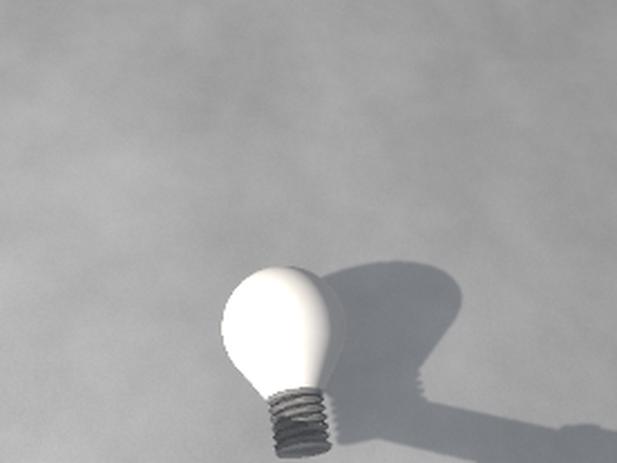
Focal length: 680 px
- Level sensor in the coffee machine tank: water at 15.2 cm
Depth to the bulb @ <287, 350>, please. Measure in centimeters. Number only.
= 19.1
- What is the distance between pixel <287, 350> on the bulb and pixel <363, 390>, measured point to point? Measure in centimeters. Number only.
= 4.6
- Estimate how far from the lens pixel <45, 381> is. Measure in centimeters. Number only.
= 20.1
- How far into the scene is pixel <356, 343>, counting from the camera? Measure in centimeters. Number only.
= 23.4
